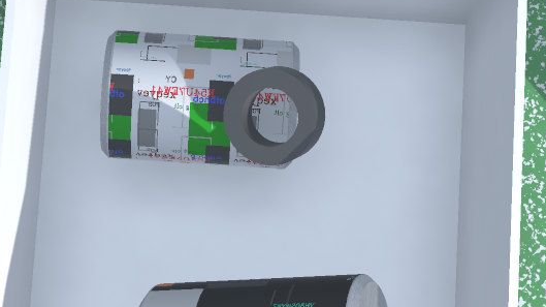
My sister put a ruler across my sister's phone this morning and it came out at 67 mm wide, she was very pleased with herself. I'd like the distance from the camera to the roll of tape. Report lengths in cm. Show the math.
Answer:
True size: about 5.6 cm
Opposite edges: (227, 134), (321, 96)
Size in the image = sqrt((321 - 227)^2 + (134 - 96)^2) = 101 px
Focal length: about 1540 px
Distance = focal length * true size / size in the image = 1540 * 5.6 / 101 = 85.4 cm
